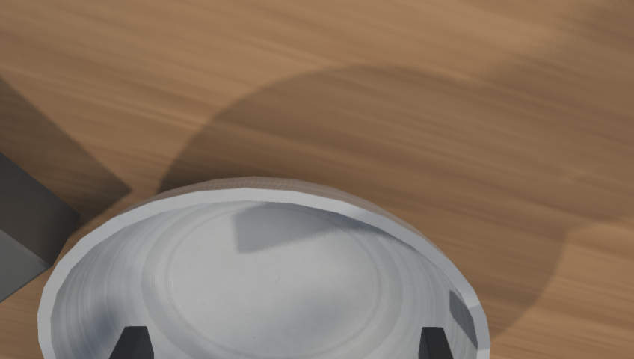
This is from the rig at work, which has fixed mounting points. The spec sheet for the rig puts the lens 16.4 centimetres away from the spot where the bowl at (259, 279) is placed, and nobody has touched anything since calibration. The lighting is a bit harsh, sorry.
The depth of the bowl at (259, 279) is 16.4 centimetres.
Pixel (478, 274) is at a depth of 16.7 centimetres.
